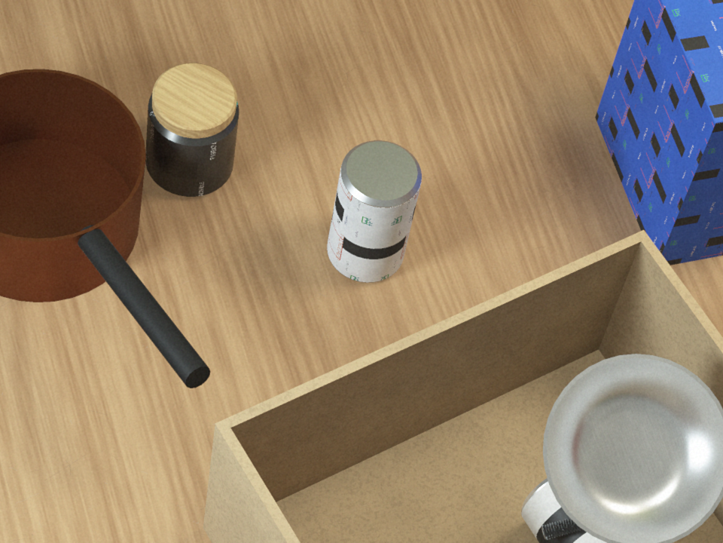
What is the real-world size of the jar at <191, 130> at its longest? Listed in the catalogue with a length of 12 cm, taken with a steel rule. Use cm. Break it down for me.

Actual size: about 12.0 cm, as given
There's nothing to calculate: the length is 12.0 cm.
